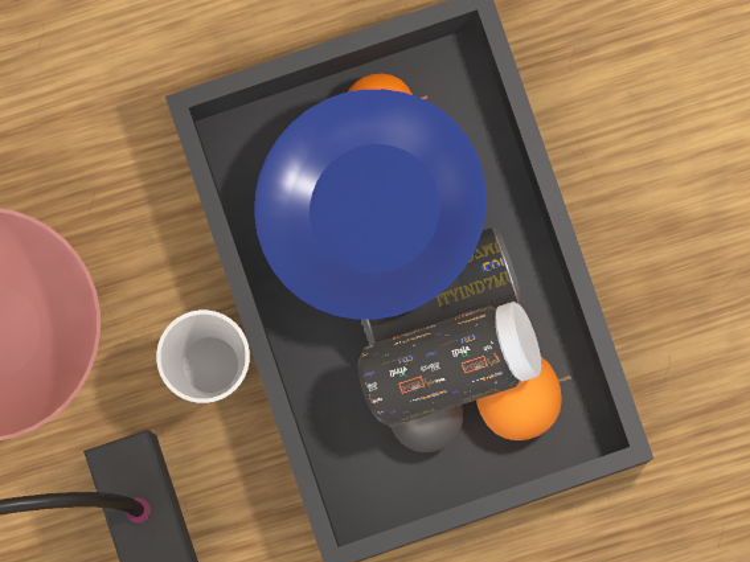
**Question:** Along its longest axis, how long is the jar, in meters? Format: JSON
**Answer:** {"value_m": 0.13}

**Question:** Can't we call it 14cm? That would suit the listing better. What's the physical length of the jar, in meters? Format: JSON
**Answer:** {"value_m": 0.13}

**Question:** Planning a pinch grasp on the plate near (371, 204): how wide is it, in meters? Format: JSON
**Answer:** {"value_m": 0.18}

